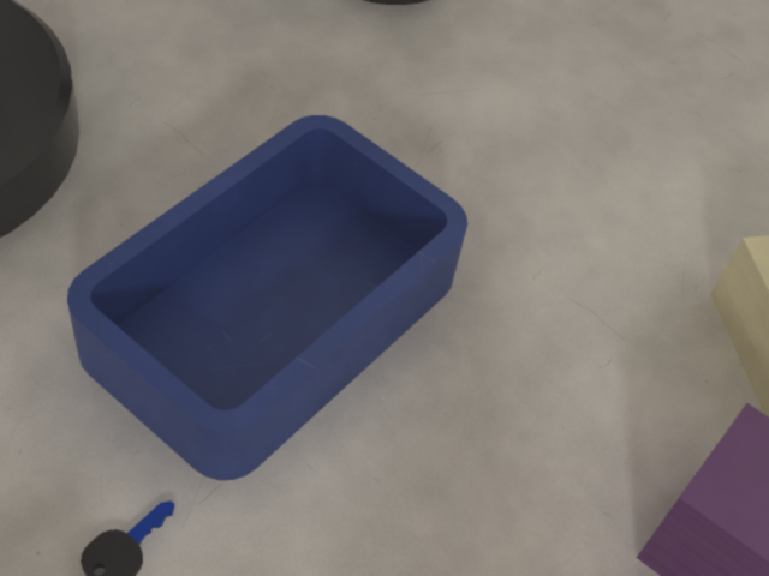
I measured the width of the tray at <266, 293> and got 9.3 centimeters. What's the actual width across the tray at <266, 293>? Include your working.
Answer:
True size ≈ 9.3 cm, as given
There's nothing to calculate: the width is 9.3 cm.
